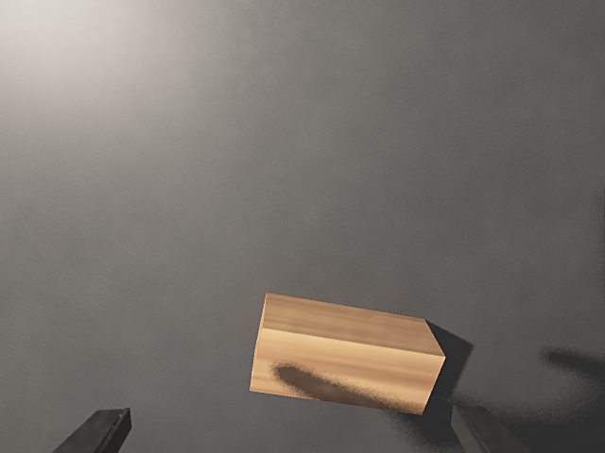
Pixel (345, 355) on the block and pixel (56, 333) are 5 inches apart.
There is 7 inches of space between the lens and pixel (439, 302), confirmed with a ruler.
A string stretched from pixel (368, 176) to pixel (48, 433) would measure 8 inches.
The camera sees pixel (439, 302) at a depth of 7 inches.
